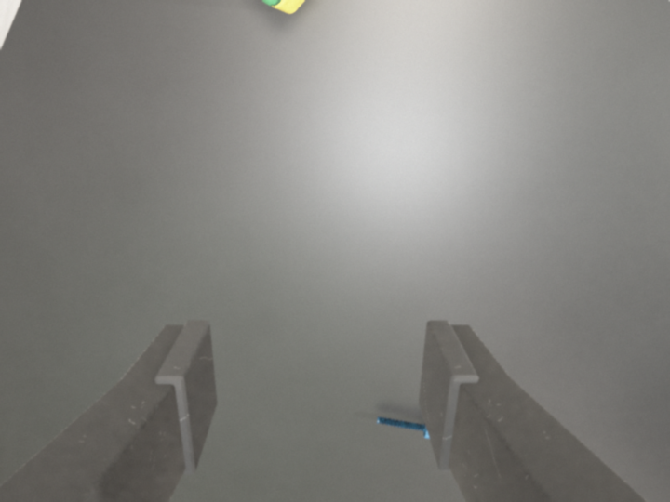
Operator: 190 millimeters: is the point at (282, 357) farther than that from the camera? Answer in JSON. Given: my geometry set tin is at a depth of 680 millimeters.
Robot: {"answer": true}
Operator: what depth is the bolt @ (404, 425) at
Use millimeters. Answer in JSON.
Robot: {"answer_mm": 243}
